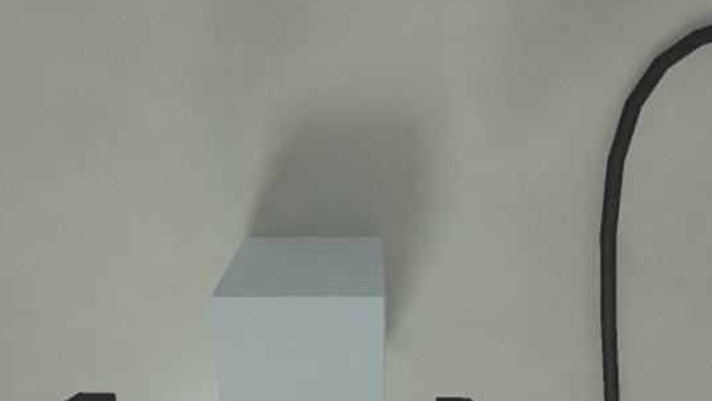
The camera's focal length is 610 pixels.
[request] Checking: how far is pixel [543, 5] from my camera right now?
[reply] About 14.7 centimeters.
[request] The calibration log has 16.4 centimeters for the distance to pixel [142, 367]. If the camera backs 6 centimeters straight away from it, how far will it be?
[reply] 22.4 centimeters.
